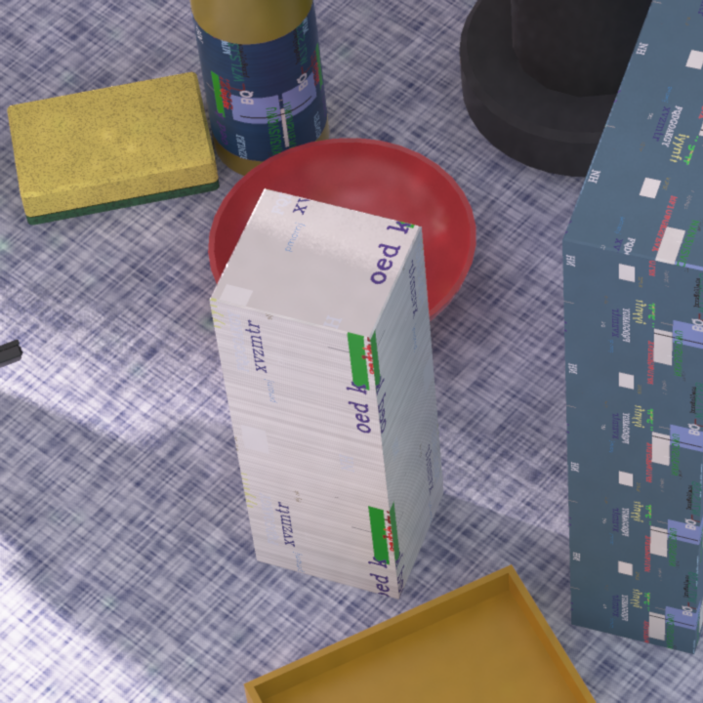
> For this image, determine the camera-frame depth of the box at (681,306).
1.141 meters
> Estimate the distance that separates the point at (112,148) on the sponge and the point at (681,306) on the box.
0.473 meters
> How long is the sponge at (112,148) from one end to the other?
0.102 meters
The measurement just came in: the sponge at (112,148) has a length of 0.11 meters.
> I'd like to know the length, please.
0.11 meters
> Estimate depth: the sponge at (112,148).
1.636 meters
